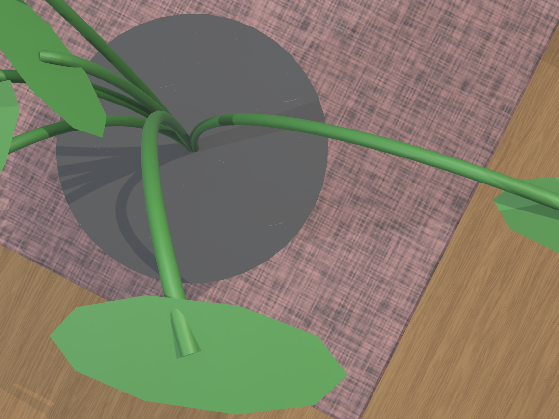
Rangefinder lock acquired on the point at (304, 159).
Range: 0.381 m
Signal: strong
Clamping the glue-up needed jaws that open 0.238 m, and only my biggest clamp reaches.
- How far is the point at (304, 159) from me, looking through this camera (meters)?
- 0.381 m
